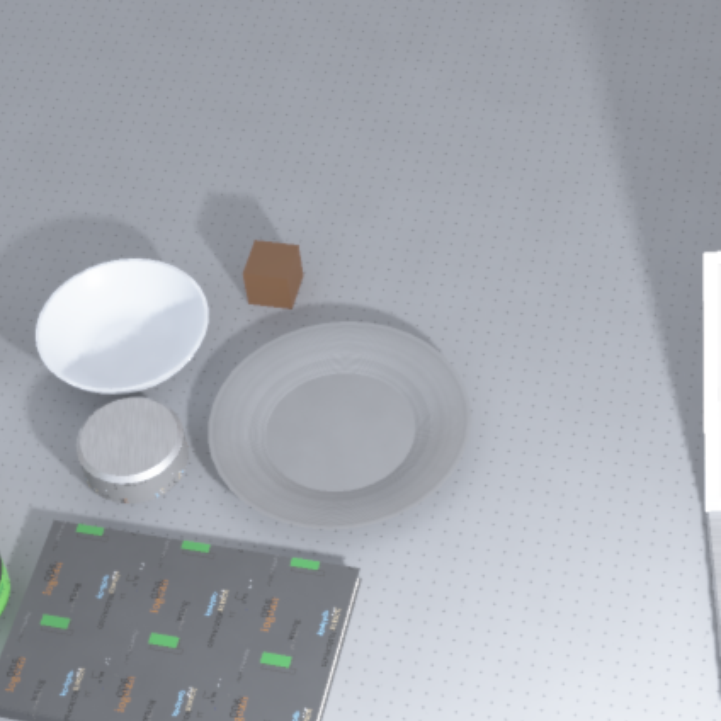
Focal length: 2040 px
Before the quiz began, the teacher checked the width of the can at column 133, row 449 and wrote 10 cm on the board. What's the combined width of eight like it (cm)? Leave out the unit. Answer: 80
